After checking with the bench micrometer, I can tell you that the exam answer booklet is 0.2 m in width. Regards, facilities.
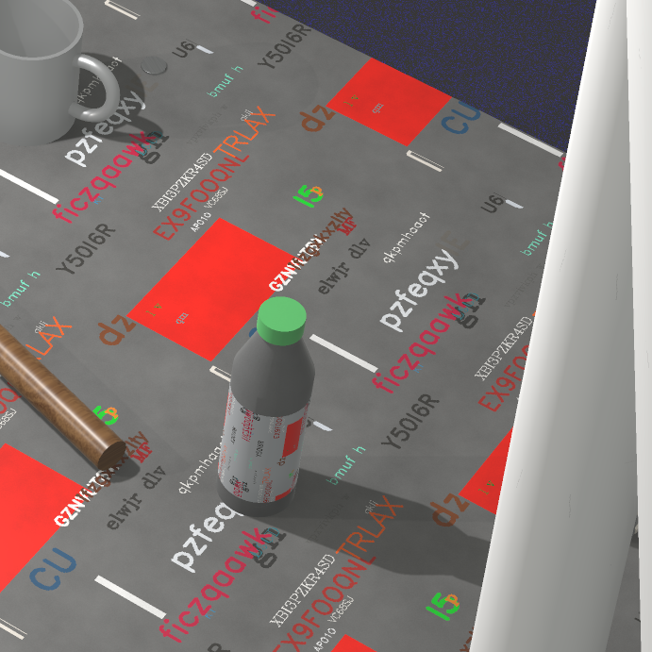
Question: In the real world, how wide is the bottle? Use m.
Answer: 0.05

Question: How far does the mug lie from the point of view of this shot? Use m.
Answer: 2.36

